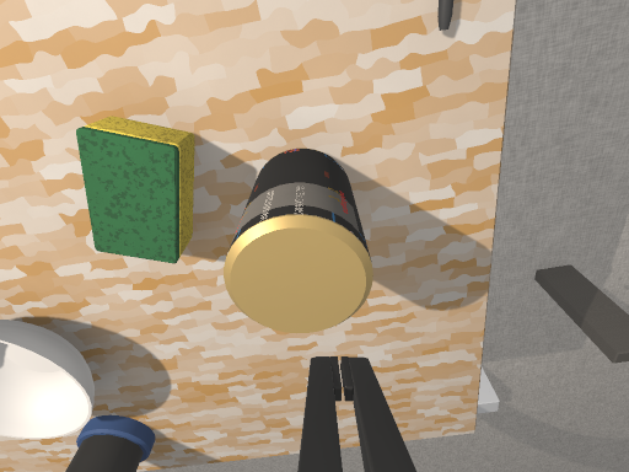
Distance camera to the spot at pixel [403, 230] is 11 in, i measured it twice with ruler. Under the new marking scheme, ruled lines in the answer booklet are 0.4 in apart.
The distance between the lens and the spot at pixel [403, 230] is 11 in.
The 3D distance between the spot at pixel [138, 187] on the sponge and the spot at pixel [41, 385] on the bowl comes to 12.9 in.
